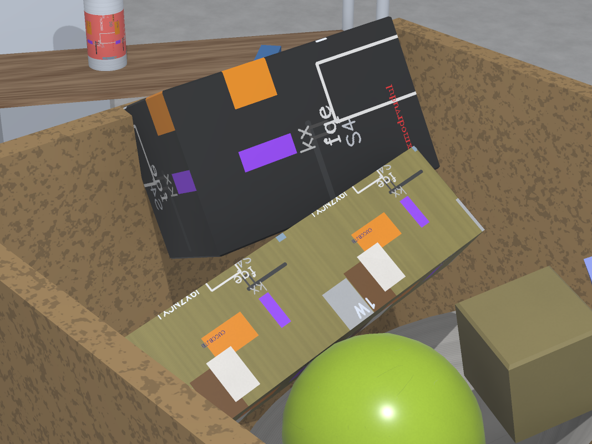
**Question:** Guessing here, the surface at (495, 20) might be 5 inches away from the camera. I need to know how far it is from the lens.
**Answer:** ~122.8 inches.

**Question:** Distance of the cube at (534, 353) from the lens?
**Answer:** ~17.5 inches.

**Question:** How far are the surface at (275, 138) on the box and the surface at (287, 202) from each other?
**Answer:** ~1.1 inches.

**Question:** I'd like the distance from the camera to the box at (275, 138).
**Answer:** ~20.1 inches.

